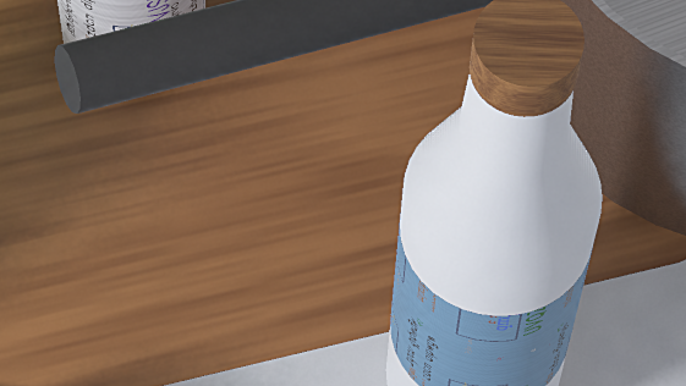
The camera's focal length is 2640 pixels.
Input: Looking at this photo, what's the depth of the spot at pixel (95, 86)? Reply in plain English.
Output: Looks like 0.807 m.
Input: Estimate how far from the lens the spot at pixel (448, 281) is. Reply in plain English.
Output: Close to 0.792 m.
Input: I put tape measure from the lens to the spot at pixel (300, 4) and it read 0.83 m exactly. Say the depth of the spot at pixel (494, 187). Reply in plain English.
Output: Depth: 0.754 m.
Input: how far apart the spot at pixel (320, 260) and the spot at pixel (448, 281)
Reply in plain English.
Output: It comes to 0.15 m.
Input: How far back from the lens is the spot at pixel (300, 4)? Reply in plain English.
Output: It's 0.83 m.
